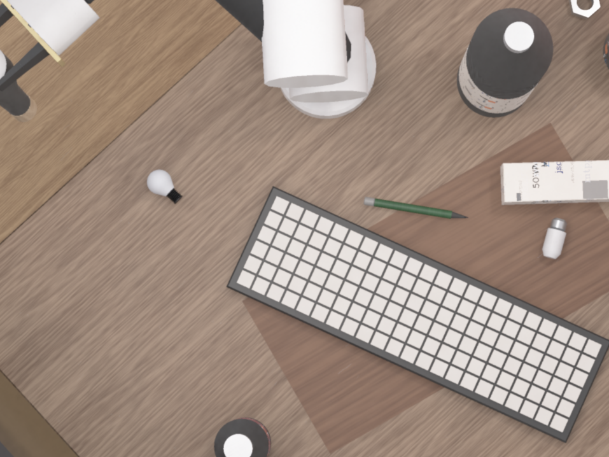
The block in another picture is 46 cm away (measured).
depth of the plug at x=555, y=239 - 244 cm
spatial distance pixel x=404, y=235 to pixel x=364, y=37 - 25 cm
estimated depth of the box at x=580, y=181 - 243 cm
